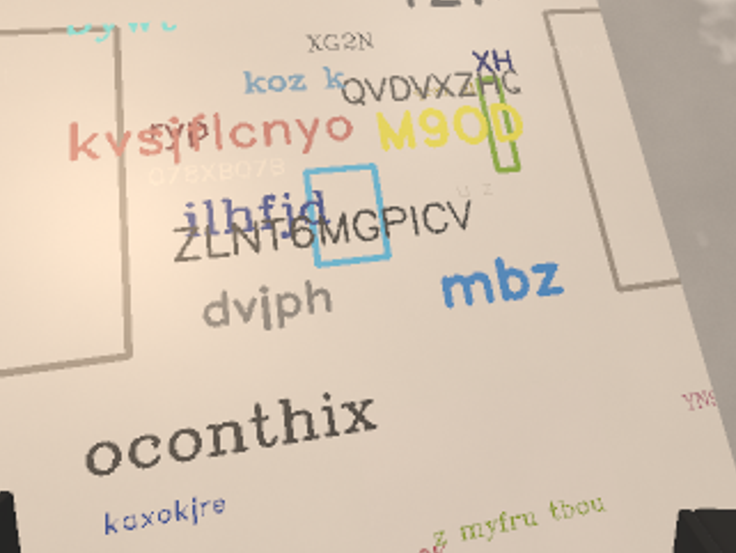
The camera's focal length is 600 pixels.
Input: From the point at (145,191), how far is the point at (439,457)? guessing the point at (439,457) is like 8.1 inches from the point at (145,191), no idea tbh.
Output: 3.8 inches
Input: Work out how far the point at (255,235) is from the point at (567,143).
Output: 3.5 inches
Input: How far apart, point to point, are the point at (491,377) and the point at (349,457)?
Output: 1.5 inches
